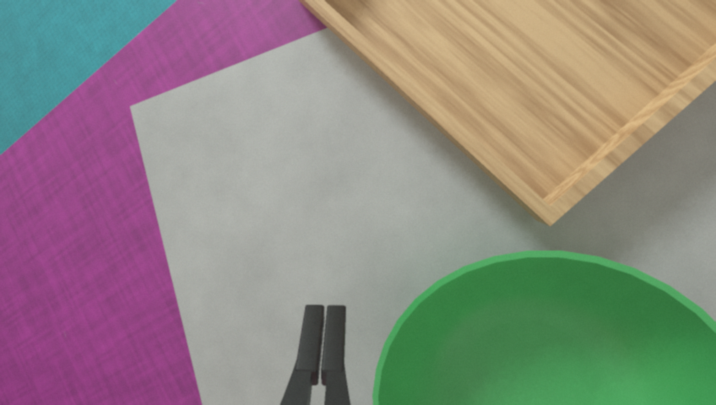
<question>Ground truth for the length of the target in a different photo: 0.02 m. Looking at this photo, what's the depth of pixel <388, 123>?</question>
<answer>Depth: 0.214 m.</answer>
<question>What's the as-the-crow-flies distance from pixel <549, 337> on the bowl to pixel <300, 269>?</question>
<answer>Around 0.152 m.</answer>
